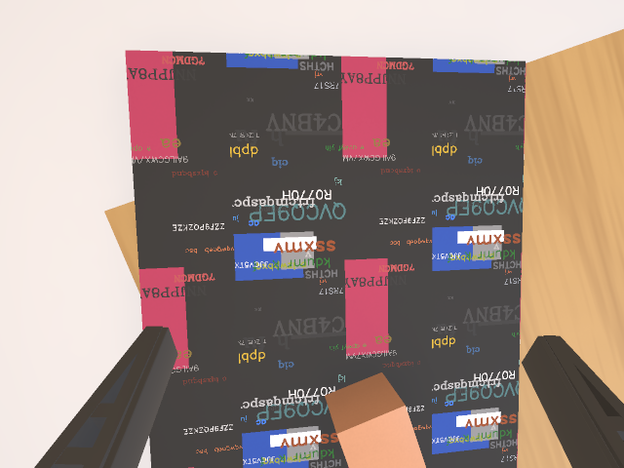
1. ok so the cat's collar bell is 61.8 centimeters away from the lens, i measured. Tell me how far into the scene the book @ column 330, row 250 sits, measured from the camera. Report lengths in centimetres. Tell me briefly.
13.9 centimeters, roughly.
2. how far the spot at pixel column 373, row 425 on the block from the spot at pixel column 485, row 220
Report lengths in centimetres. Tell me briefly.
It's about 8.8 centimeters.
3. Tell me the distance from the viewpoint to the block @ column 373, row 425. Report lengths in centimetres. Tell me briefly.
Its depth is about 12.1 centimeters.
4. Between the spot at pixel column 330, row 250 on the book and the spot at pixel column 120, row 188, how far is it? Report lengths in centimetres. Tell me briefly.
It's about 8.3 centimeters.
